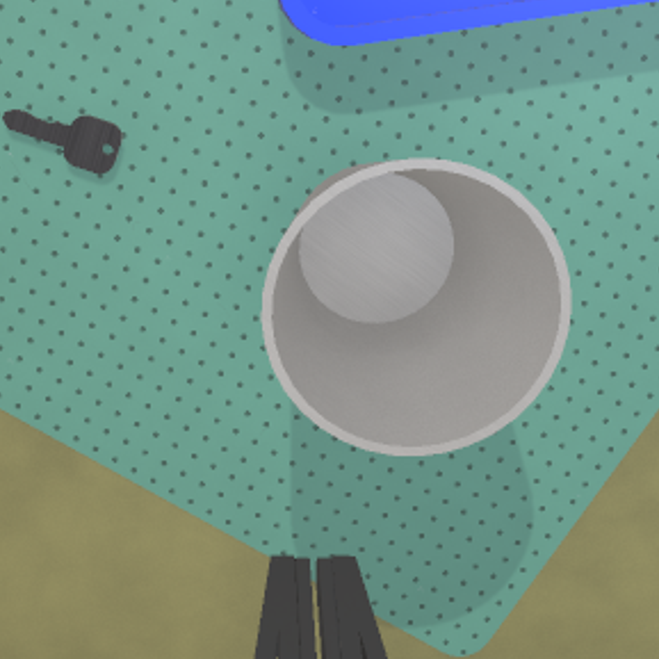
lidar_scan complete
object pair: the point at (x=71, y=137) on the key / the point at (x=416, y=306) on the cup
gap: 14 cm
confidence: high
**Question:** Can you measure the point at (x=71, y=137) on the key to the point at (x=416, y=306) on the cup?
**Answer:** 14 cm

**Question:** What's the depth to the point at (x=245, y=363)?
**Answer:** 38.6 cm

